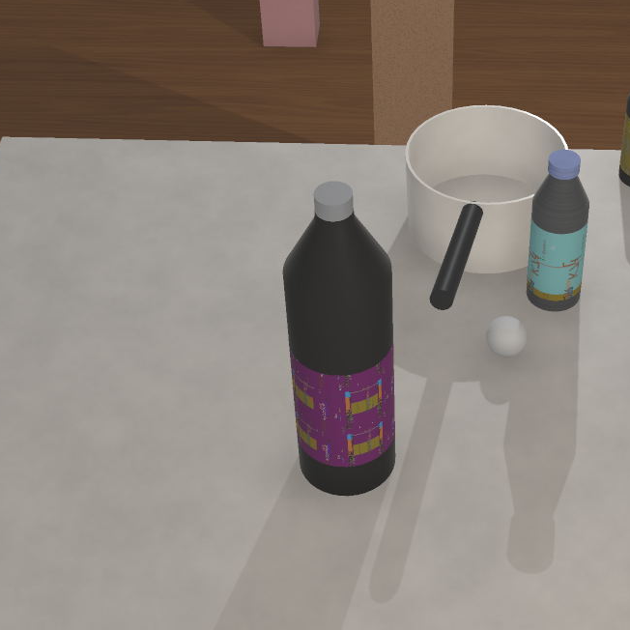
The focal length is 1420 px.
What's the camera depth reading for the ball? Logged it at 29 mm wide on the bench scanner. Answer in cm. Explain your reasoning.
Real span = 2.9 cm (your figure)
Endpoints: (486, 336), (526, 336)
Span in pixels = 526 - 486 = 40 px
Distance = focal length · real span / span in pixels = 1420 · 2.9 / 40 = 103.0 cm
